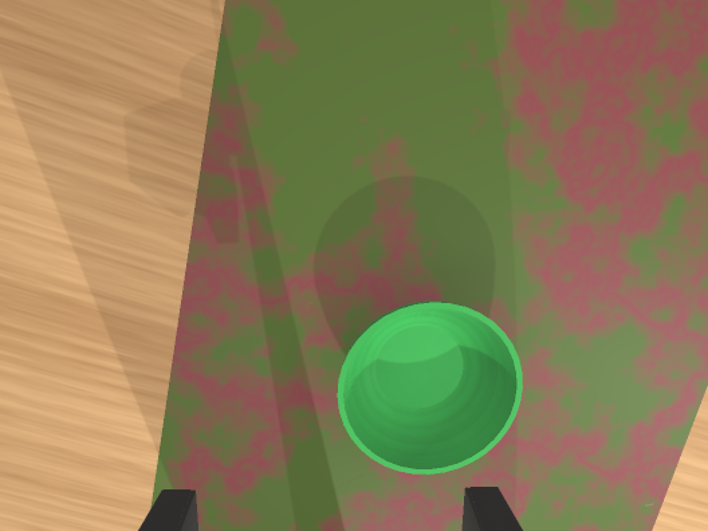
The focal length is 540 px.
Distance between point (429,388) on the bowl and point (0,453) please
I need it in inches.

9.6 inches.

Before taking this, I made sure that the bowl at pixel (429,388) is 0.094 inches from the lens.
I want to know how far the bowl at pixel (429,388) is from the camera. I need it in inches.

I think there's been a mix-up: it looks like 12 inches, not 0.094 inches.

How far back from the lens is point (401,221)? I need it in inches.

11.2 inches.

